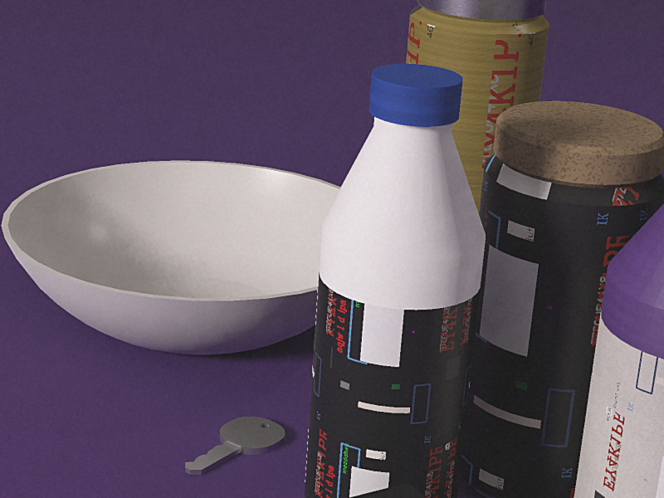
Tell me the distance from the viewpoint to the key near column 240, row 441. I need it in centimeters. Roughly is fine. 60
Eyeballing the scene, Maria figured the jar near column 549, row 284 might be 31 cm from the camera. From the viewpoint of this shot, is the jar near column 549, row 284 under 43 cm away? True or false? False.
